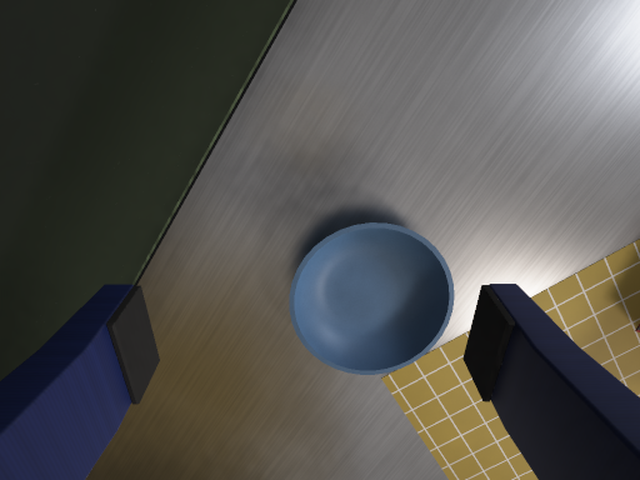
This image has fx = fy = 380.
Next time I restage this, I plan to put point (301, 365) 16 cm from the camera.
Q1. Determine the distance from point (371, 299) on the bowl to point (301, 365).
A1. About 6.8 cm

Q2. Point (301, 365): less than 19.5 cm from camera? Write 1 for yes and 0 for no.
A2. 0

